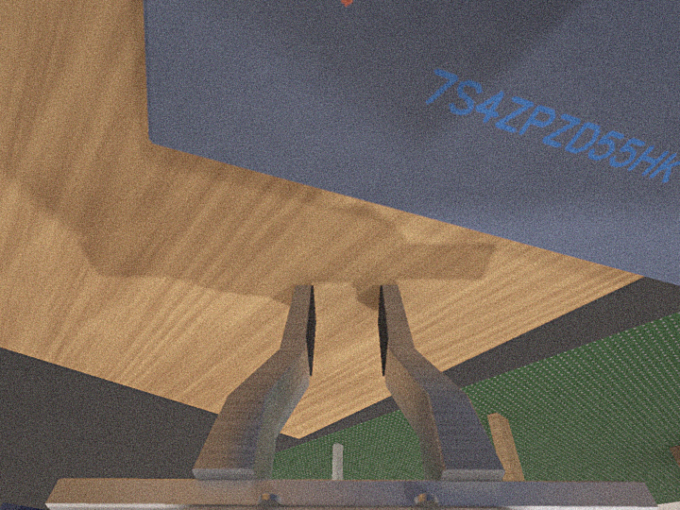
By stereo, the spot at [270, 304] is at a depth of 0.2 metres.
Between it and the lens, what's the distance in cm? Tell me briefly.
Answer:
20 cm.
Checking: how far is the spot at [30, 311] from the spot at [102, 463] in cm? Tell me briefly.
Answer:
Straight line: 27.9 cm.
